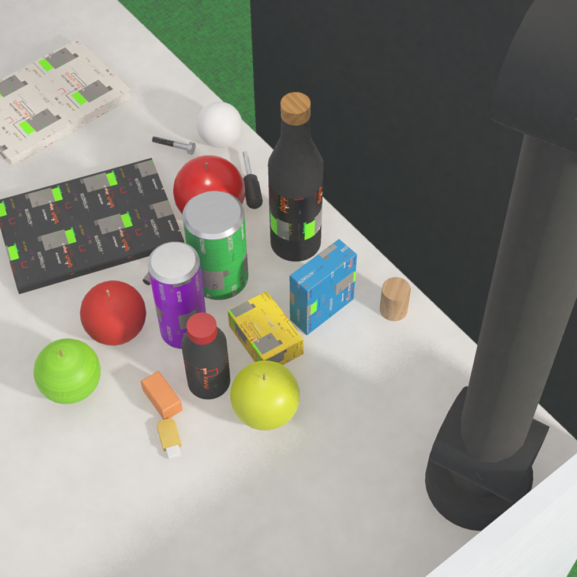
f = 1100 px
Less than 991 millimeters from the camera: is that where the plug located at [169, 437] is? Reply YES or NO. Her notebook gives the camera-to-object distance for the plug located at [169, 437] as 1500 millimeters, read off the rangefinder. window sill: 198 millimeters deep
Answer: NO
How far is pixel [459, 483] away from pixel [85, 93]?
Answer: Straight line: 926 millimeters.
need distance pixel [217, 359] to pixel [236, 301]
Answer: 189 millimeters
